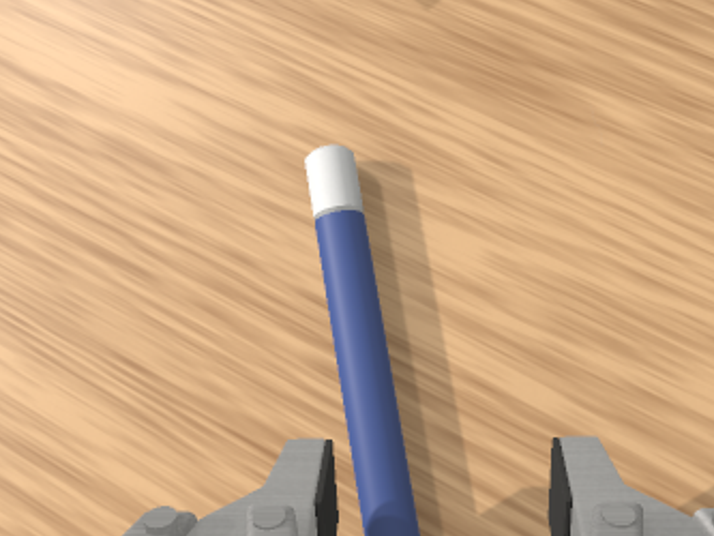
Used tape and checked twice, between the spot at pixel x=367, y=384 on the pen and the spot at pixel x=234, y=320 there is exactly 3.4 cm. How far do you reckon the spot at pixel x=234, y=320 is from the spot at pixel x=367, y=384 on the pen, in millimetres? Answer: 34 mm
